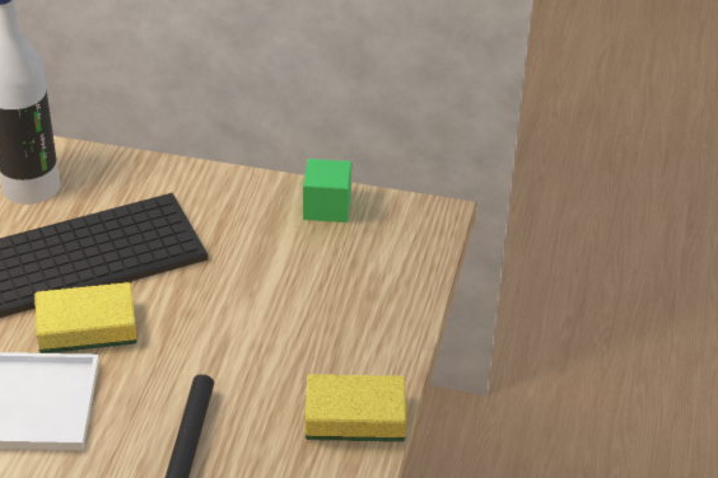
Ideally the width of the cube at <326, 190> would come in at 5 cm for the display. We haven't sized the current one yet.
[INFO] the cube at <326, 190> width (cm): 6
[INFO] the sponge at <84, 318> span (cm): 11
